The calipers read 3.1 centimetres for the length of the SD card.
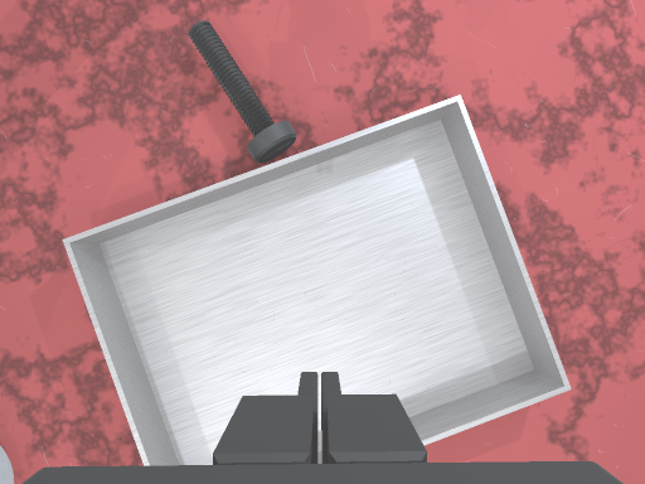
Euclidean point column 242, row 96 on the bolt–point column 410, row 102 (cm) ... 13.5
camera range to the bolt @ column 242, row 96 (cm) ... 32.6
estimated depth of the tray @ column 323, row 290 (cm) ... 34.9
